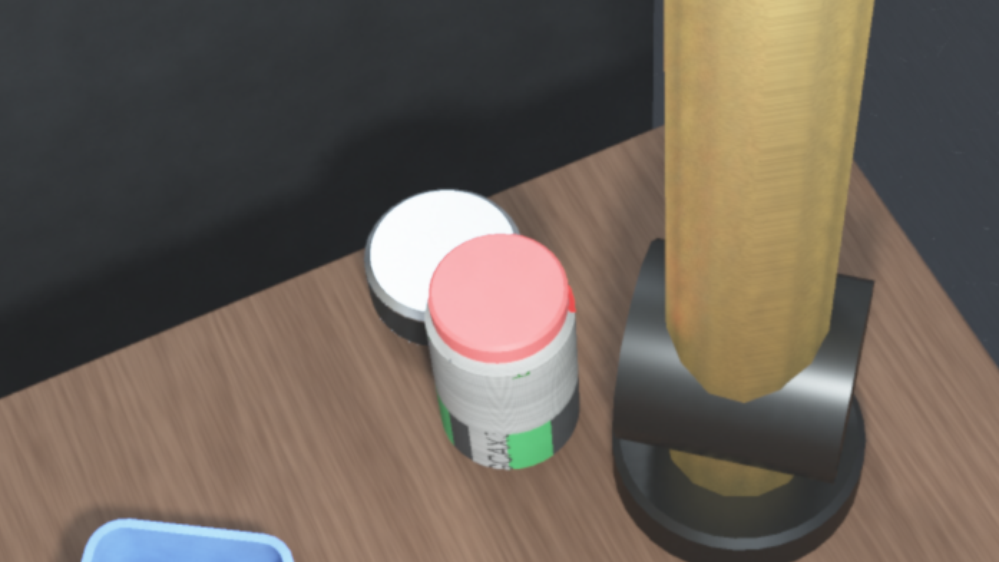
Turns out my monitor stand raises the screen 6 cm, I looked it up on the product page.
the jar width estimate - 7 cm
